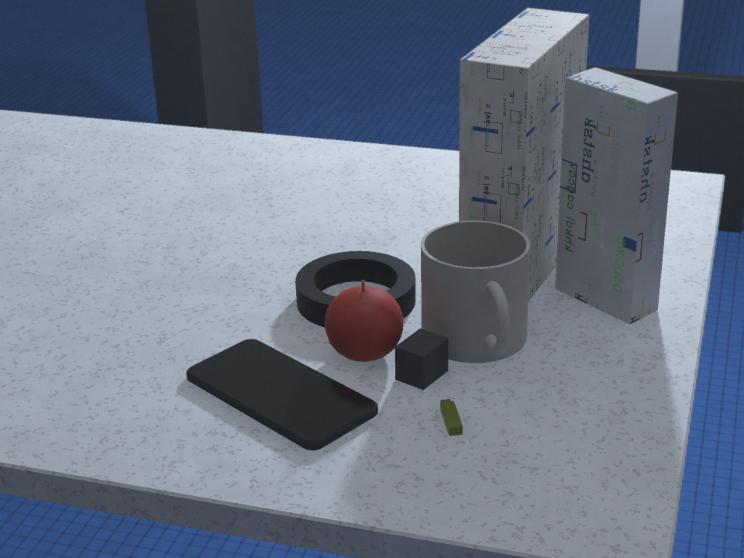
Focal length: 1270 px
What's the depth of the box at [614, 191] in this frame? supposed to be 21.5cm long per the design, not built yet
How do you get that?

Real size ≈ 20.7 cm
Edges: (600, 310), (622, 76)
Size in pixels = √((622 - 600)² + (310 - 76)²) = 235 px
Depth = focal length · real size / size in pixels = 1270 · 20.7 / 235 = 111.9 cm
